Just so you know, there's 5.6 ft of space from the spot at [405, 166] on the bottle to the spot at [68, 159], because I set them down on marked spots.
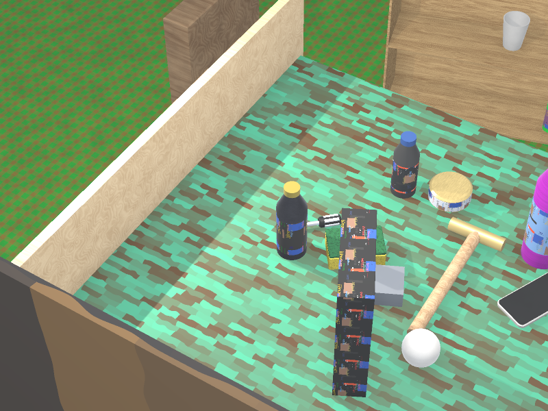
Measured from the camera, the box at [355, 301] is 5.6 ft away.
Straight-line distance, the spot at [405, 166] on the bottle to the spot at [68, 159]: 5.6 ft.
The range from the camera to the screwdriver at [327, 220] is 7 ft.
